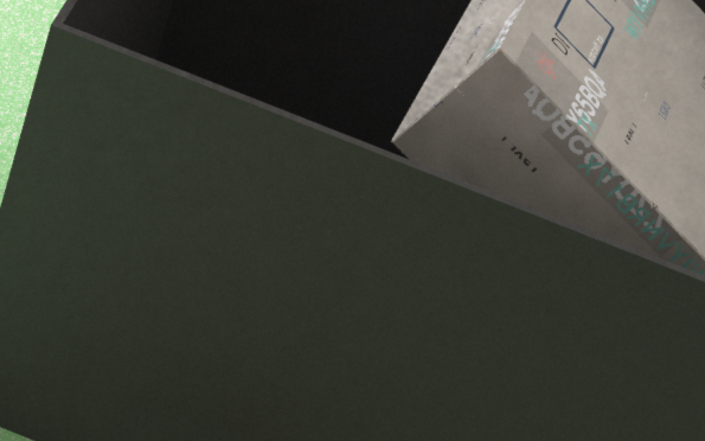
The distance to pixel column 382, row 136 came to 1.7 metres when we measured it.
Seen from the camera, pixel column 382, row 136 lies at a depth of 1.7 metres.
